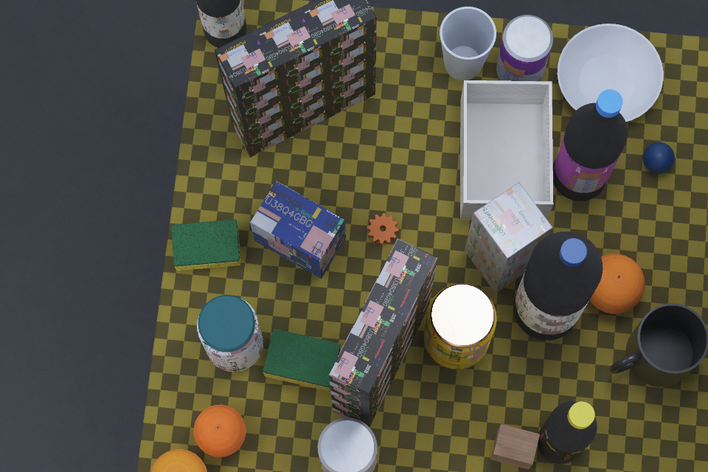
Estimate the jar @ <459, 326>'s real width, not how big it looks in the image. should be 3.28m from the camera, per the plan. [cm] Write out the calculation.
Depth ≈ 212.1 cm
Endpoints: (426, 318), (493, 334)
Span in pixels = sqrt((493 - 426)^2 + (334 - 318)^2) = 69 px
Focal length ≈ 1710 px
Physical span = depth * span in pixels / focal length = 212.1 * 69 / 1710 = 8.6 cm
